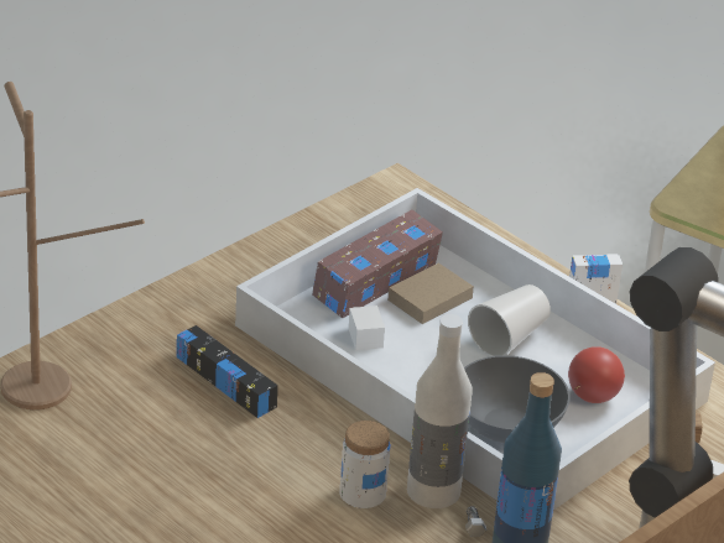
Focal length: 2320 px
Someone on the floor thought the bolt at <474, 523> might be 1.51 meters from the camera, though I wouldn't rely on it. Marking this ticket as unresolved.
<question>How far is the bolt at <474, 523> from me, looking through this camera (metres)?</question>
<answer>3.18 meters</answer>
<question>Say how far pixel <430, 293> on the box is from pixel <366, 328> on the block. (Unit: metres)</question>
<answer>0.15 meters</answer>
